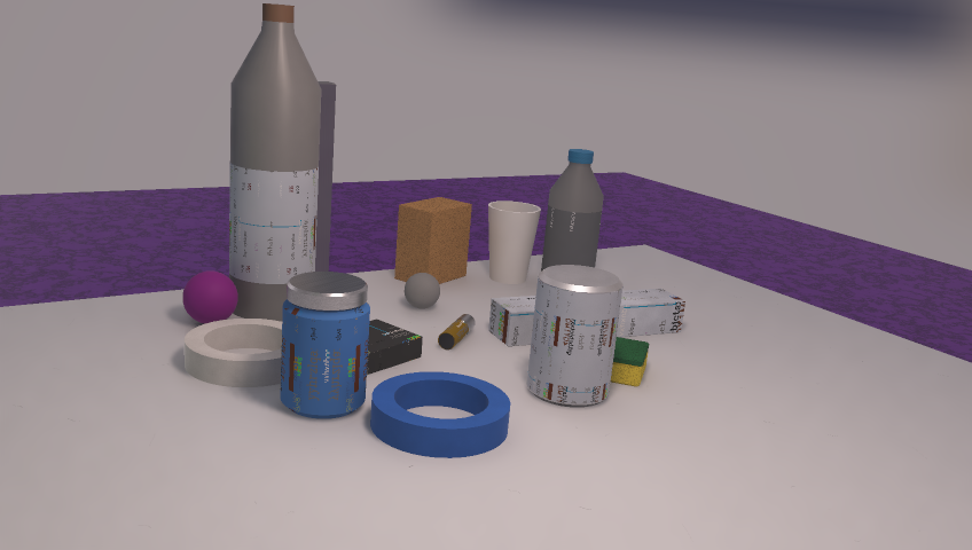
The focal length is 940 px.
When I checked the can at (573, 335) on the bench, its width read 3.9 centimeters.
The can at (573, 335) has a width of 3.9 centimeters.
